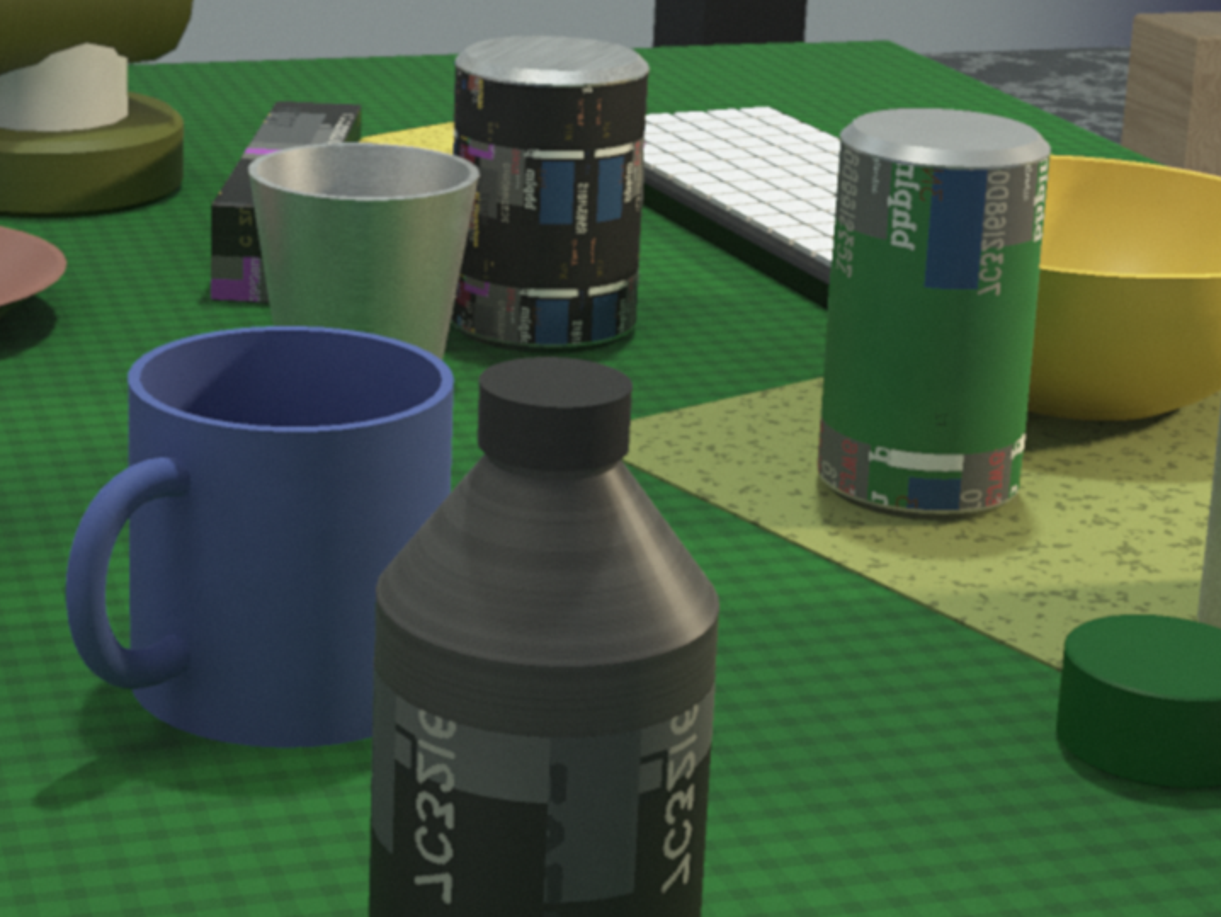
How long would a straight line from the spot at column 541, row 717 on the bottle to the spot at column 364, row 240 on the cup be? 43.2 centimetres
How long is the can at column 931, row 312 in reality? 13.1 centimetres
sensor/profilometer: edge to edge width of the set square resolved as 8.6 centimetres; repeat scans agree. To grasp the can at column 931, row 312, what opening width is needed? 6.4 centimetres
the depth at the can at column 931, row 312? 81.5 centimetres
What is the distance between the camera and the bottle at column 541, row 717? 49.2 centimetres
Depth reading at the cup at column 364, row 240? 91.2 centimetres
